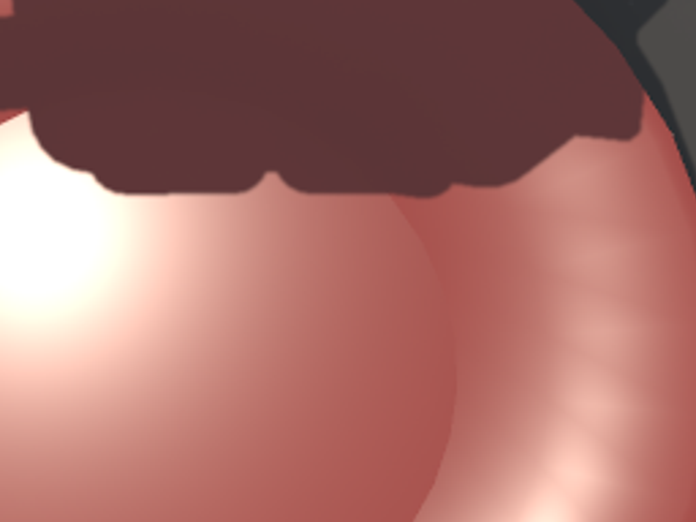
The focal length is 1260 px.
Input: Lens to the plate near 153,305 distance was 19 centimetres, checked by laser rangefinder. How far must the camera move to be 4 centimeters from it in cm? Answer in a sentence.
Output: Going by the figure you gave, it's 15 centimeters.
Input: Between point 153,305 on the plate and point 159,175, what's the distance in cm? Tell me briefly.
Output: Straight line: 2 centimeters.
